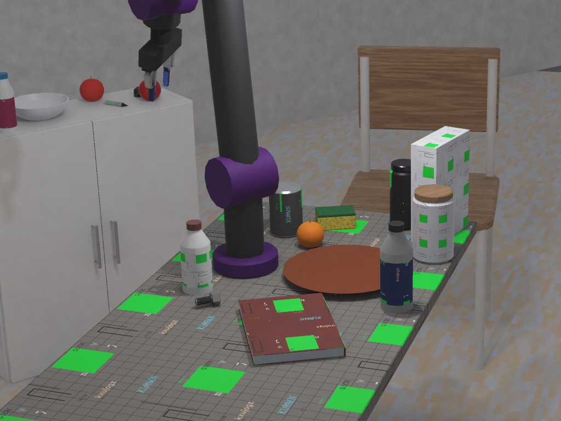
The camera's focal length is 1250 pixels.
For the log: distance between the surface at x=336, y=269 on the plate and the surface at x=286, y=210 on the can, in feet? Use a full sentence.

The segment joining the surface at x=336, y=269 on the plate and the surface at x=286, y=210 on the can has a length of 0.7 ft.

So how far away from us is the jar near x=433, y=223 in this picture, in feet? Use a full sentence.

The camera sees the jar near x=433, y=223 at a depth of 8.4 ft.

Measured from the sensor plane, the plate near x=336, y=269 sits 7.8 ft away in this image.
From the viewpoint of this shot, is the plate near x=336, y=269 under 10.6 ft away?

yep

